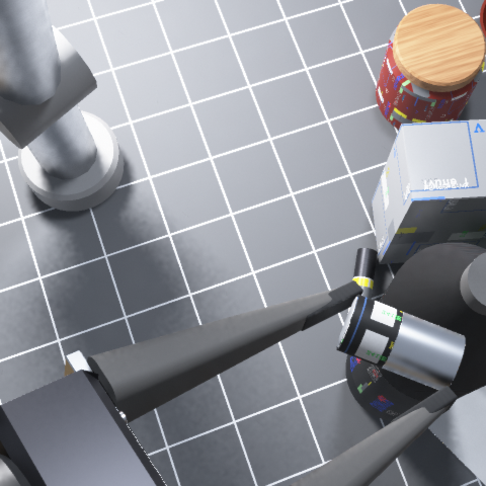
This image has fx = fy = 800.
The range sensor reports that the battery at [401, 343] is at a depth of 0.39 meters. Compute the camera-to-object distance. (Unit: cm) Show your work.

Depth ≈ 39.0 cm (your figure)
So the depth is 39.0 cm.
